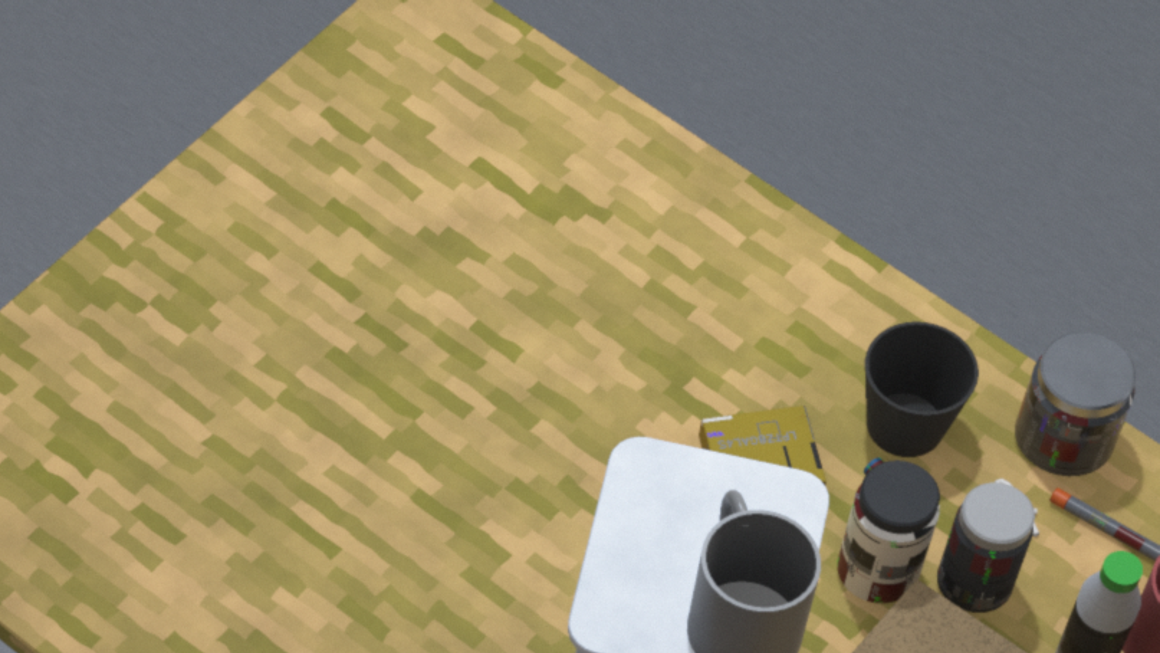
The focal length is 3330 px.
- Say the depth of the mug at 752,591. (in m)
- 2.3 m.
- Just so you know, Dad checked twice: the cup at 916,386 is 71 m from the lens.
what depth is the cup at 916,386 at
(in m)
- I think there's been a mix-up: it looks like 2.75 m, not 71 m.
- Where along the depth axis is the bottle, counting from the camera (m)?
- 2.54 m.
